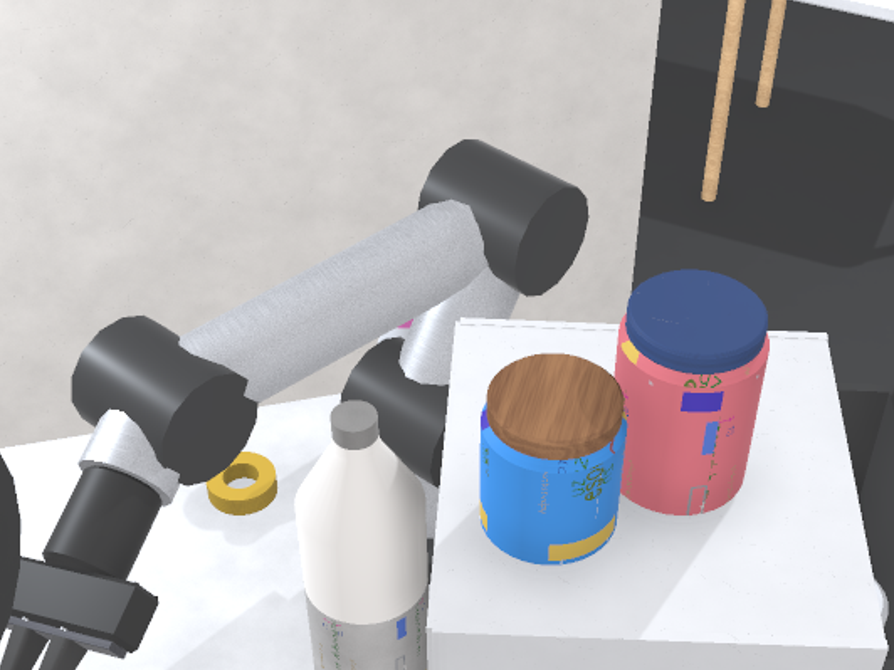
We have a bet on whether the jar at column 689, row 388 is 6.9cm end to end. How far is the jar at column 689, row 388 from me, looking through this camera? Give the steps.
Physical span ≈ 14.7 cm
Opposite edges: (676, 515), (700, 271)
Span in pixels = √((700 − 676)² + (515 − 271)²) = 245 px
Focal length ≈ 1420 px
Depth = focal length × physical span / span in pixels = 1420 × 14.7 / 245 = 85.2 cm
